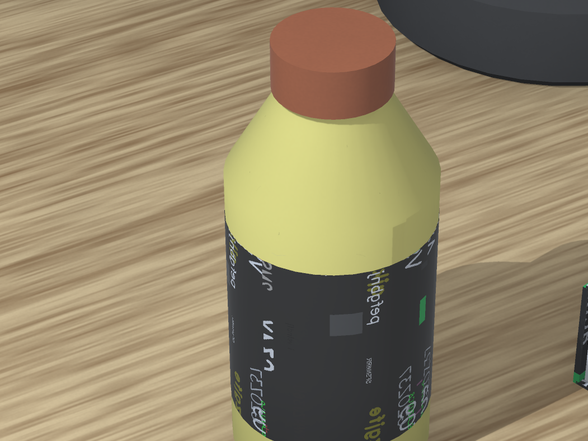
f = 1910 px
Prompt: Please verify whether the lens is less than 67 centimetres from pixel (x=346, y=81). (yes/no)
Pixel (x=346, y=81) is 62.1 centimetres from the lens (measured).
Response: Yes

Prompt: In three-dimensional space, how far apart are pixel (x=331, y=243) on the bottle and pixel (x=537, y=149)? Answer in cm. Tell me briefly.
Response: I get 27.3 centimetres.

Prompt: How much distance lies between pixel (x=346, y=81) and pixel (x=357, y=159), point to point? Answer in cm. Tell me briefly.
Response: It comes to 2.8 centimetres.

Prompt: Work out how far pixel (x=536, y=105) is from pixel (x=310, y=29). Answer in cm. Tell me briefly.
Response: It comes to 30 centimetres.

